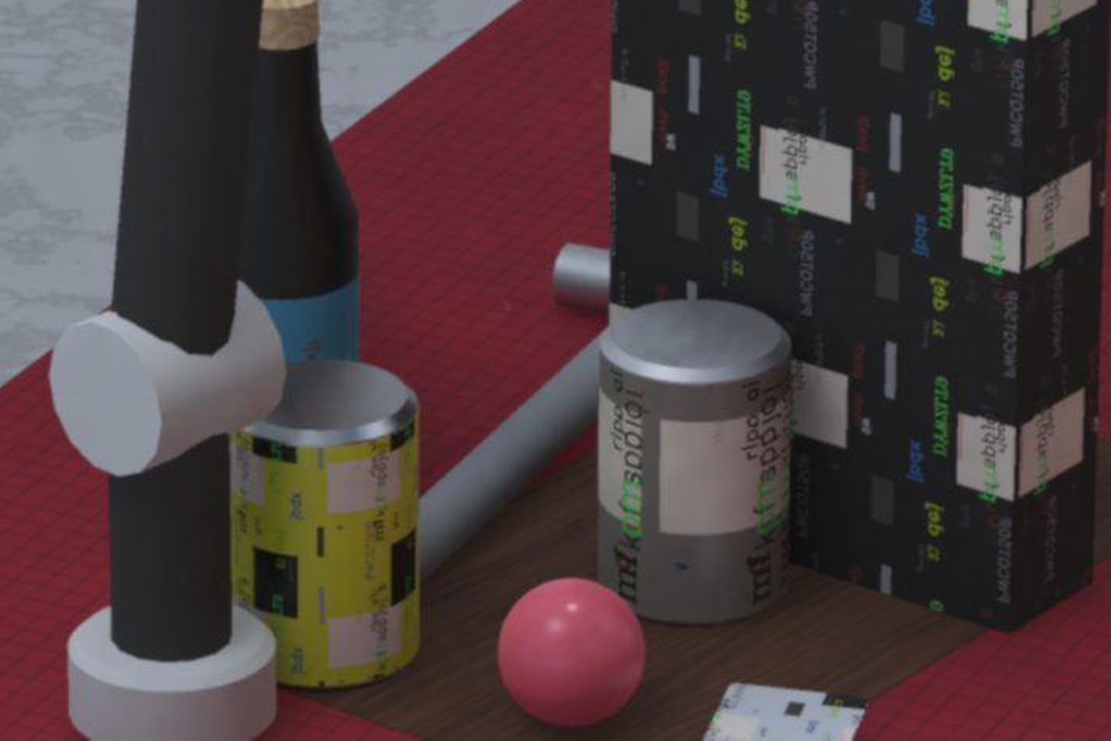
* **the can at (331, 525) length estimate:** 0.13 m
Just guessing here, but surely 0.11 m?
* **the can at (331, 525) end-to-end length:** 0.13 m
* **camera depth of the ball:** 3.12 m
